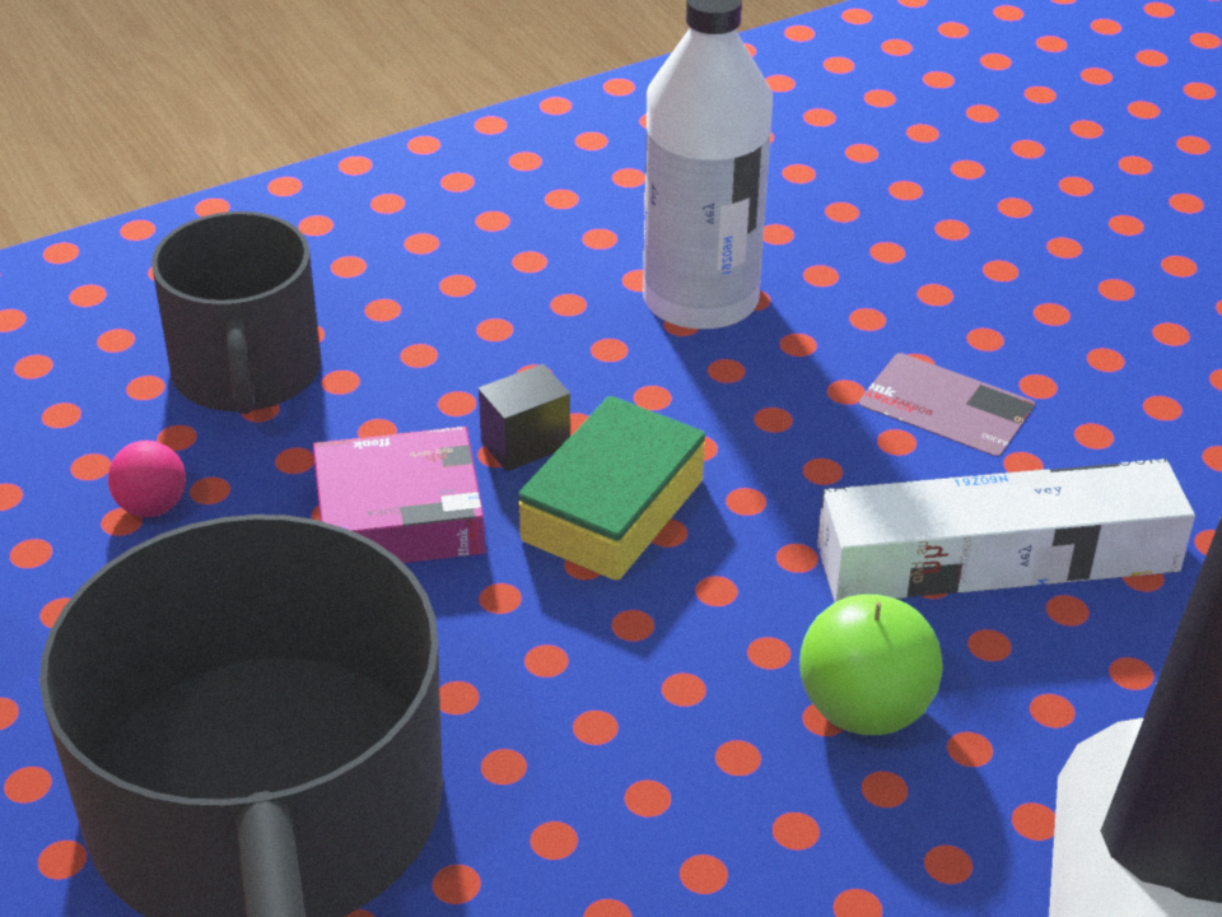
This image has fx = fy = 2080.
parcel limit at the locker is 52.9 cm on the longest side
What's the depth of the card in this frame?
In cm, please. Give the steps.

Actual span ~ 8.5 cm
Opposite edges: (878, 377), (1017, 429)
Apparent span = sqrt((1017 - 878)**2 + (429 - 377)**2) = 148 px
Depth = focal length * actual span / apparent span = 2080 * 8.5 / 148 = 119.5 cm
